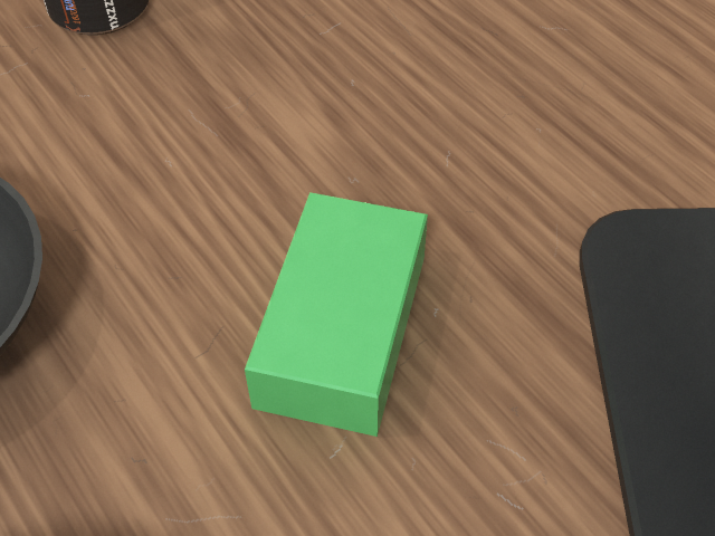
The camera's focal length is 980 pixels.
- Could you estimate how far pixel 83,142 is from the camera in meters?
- 0.456 m
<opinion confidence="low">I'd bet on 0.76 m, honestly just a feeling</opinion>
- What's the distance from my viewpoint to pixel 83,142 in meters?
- 0.456 m
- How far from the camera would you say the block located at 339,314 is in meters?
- 0.361 m
